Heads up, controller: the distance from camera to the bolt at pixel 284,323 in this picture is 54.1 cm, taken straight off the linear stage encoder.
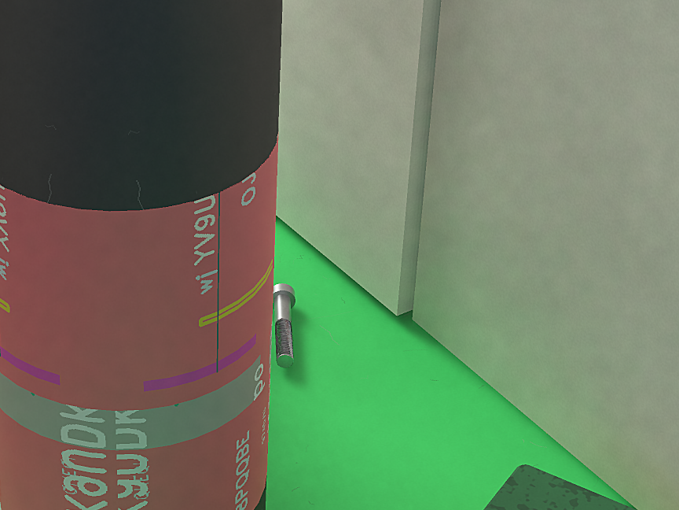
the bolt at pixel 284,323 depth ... 54.1 cm
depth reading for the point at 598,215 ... 46.2 cm
